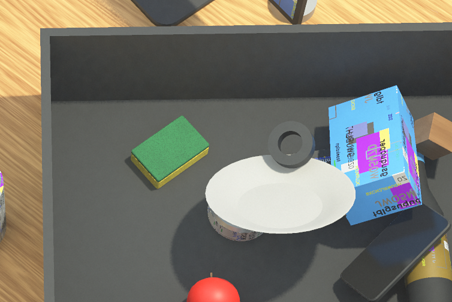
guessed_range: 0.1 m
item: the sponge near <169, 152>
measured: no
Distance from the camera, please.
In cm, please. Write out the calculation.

Actual size ≈ 9.4 cm
Opposite edges: (141, 171), (197, 131)
Apparent size = √((197 − 141)² + (171 − 131)²) = 69 px
Focal length ≈ 1560 px
Distance from the camera = focal length × actual size ÷ apparent size = 1560 × 9.4 ÷ 69 = 212.5 cm
